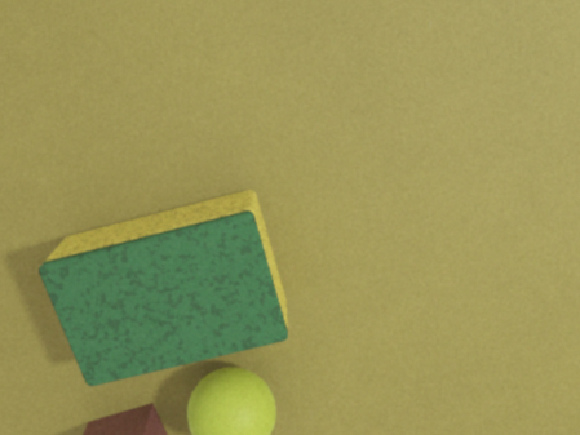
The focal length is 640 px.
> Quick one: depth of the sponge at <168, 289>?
Roughly 25 centimetres
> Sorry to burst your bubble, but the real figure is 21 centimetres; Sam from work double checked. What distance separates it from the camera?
21 centimetres
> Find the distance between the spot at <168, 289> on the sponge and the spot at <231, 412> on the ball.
Roughly 5 centimetres
